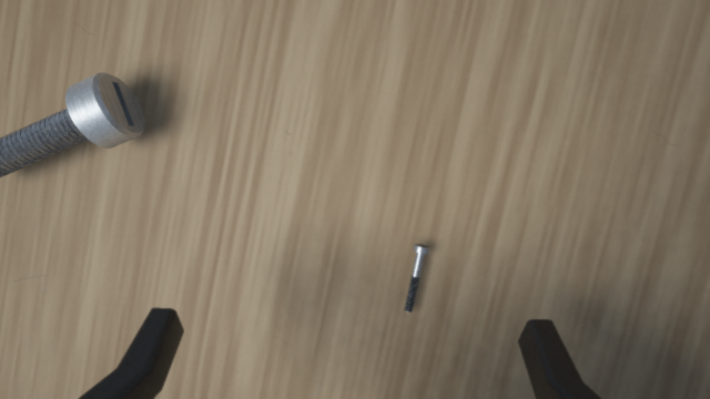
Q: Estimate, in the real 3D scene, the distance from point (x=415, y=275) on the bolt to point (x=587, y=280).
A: 56 mm
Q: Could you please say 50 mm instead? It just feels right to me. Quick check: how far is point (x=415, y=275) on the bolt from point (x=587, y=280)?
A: 56 mm
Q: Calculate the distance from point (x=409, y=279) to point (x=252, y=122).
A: 77 mm
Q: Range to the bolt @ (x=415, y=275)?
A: 143 mm
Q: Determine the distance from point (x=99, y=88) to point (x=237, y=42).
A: 46 mm
